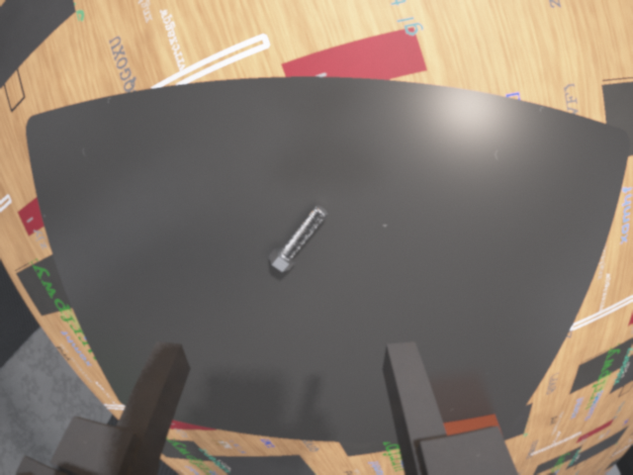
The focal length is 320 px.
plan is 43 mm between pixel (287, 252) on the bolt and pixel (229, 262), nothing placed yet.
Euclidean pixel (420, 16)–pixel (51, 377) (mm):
1759
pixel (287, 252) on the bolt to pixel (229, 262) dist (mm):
41
